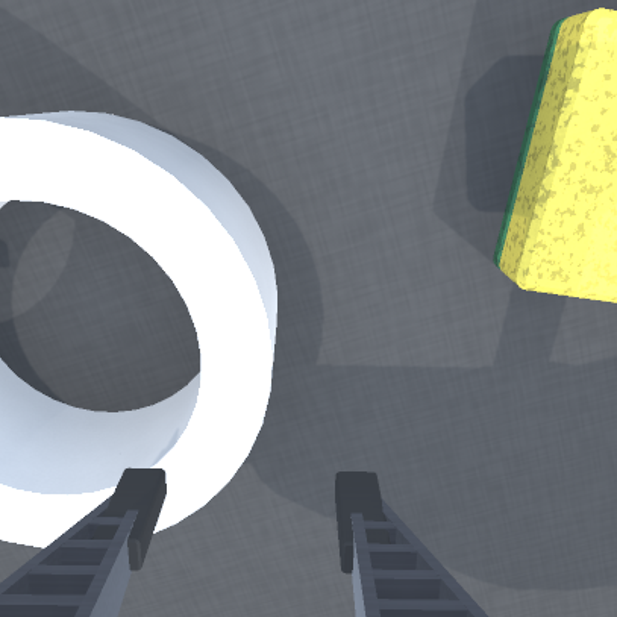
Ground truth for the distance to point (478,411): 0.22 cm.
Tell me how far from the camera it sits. It looks closer to 0.218 meters, so I'd double-check that 0.22 cm.
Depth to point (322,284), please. 0.204 meters
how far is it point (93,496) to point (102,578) 0.062 meters
